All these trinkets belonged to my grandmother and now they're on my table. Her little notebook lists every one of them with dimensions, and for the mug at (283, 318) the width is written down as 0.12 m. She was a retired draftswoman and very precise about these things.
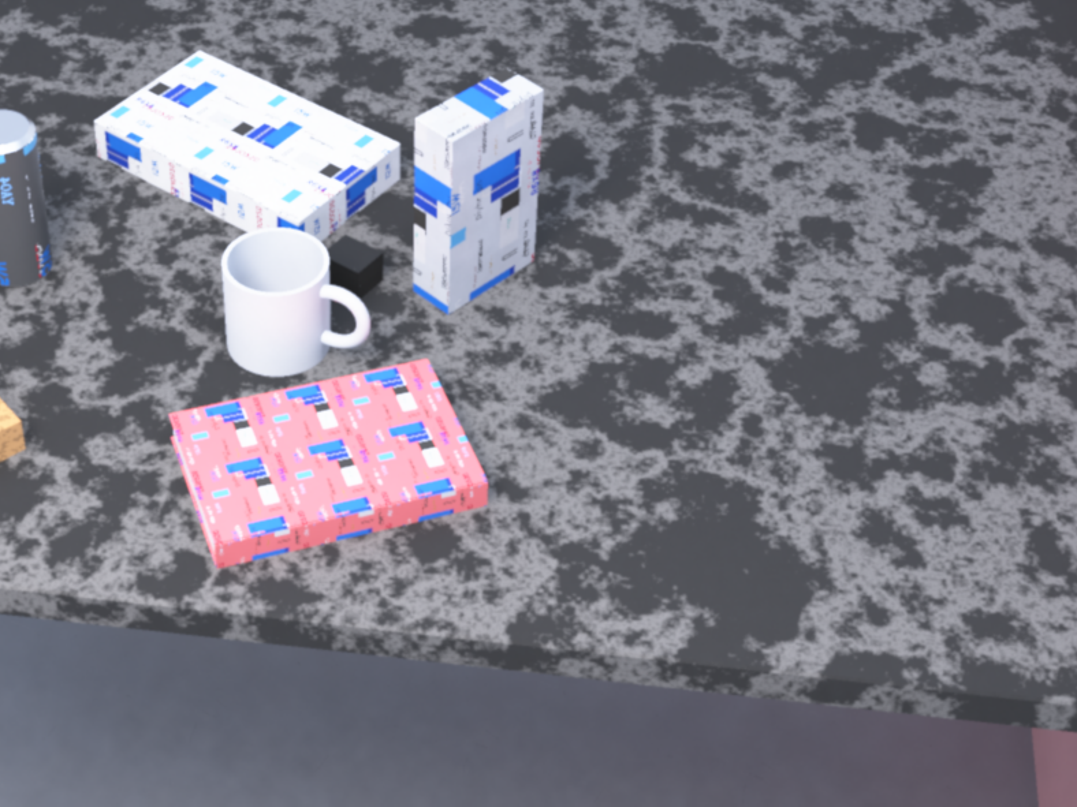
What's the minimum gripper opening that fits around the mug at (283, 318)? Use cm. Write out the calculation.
Real span ~ 12.0 cm (given)
So the width is 12.0 cm.
